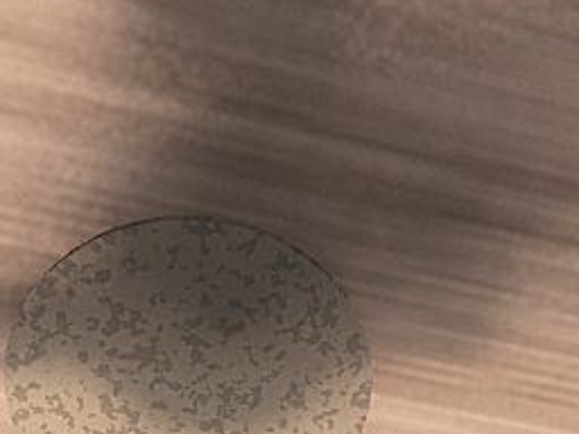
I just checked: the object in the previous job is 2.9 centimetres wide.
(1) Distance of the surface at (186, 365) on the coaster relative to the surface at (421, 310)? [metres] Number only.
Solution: 0.056
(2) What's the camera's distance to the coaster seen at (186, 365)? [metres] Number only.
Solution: 0.117
